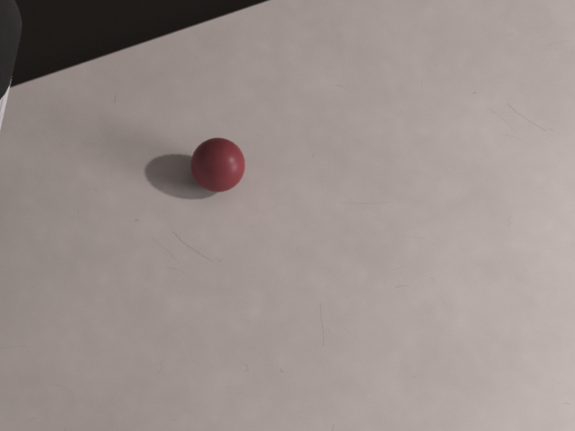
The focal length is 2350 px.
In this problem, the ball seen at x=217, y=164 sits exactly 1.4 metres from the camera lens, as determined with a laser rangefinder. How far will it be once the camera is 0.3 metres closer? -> 1.1 metres
